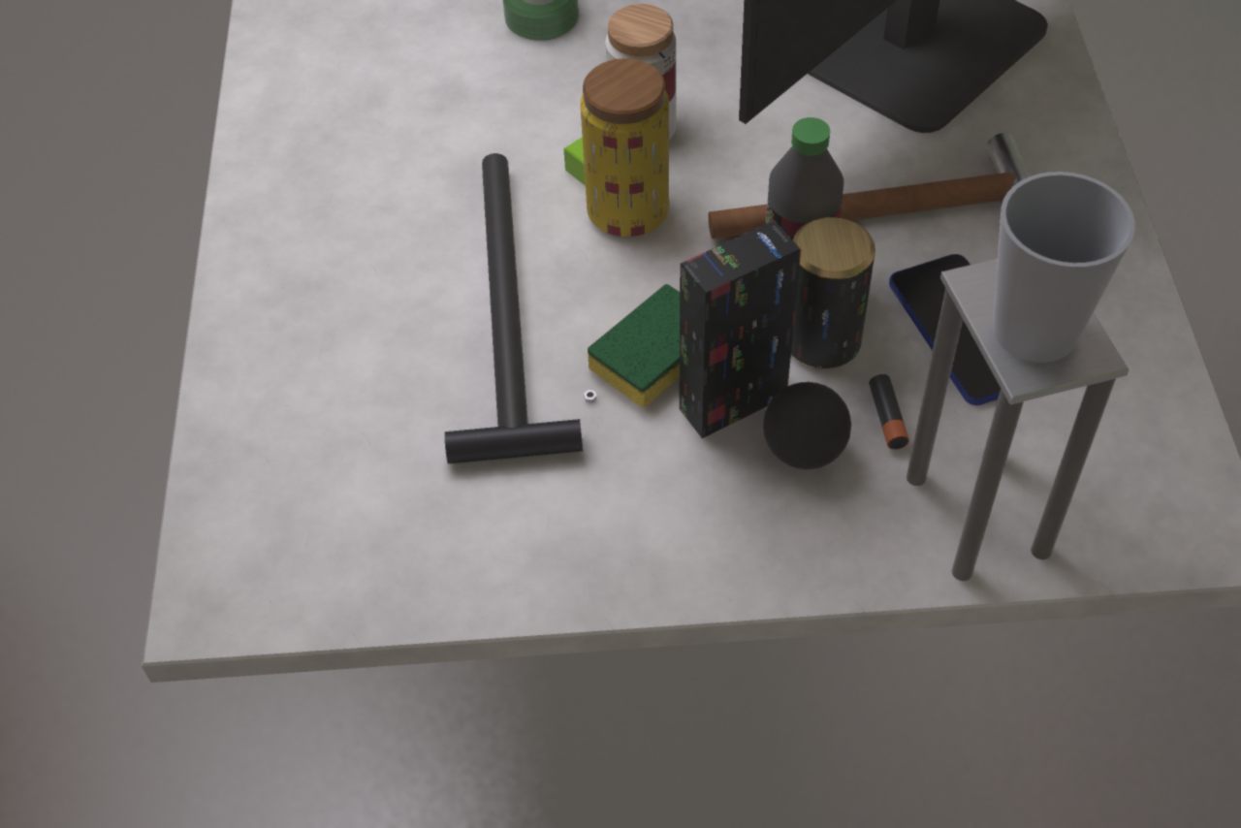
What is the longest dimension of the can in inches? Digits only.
5.1
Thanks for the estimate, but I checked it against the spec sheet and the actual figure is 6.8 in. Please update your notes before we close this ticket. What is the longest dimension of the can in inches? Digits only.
6.8
